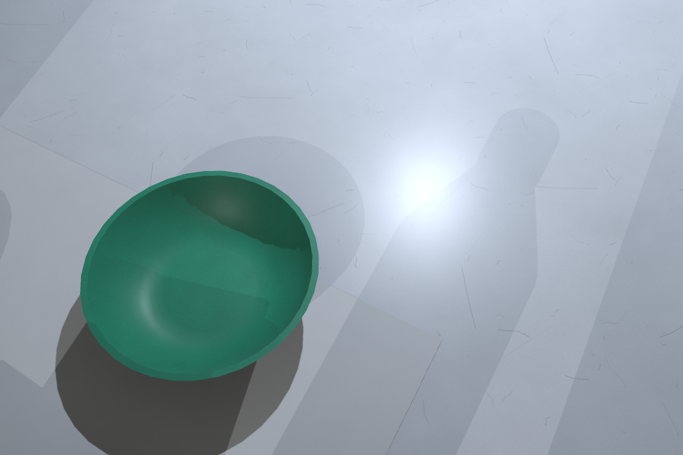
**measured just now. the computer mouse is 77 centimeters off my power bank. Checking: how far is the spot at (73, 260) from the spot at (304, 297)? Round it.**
13 centimeters

